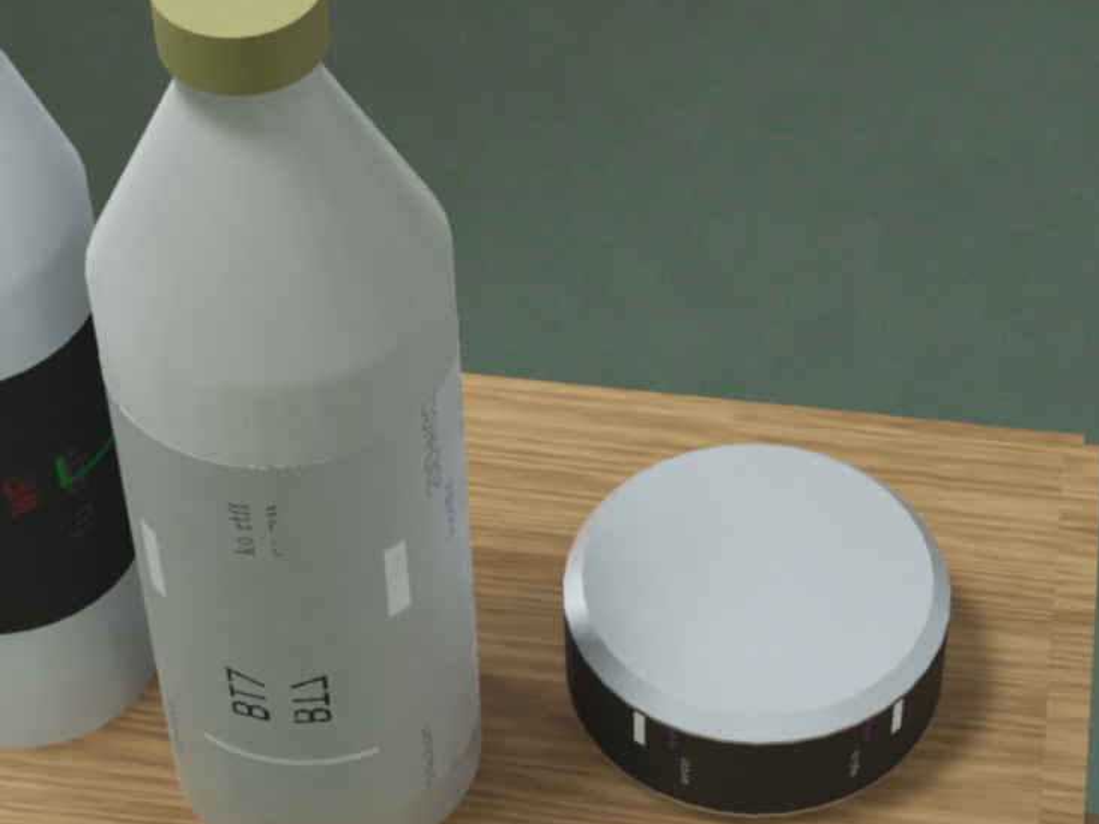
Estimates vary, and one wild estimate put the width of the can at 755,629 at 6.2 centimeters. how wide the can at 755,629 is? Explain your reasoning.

Distance ≈ 69.4 cm
Edges: (564, 630), (946, 630)
Size in pixels = 946 − 564 = 382 px
Focal length ≈ 3210 px
Actual size = distance × size in pixels ÷ focal length = 69.4 × 382 ÷ 3210 = 8.3 cm
